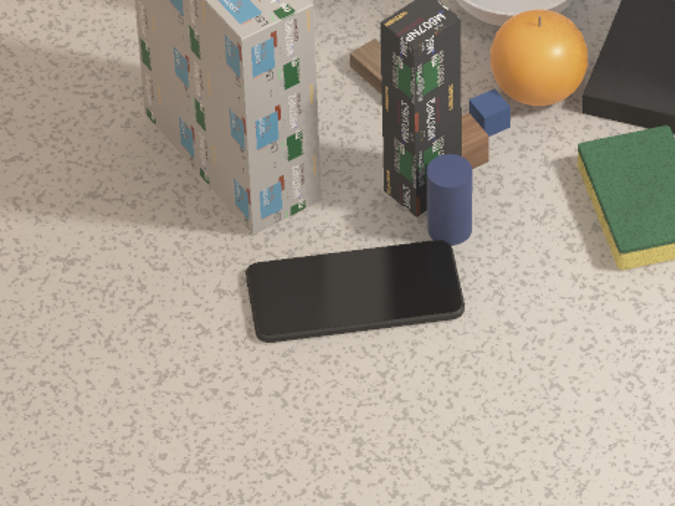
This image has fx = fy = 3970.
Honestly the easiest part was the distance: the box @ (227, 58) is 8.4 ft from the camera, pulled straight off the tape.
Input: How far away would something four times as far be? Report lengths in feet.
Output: 33.6
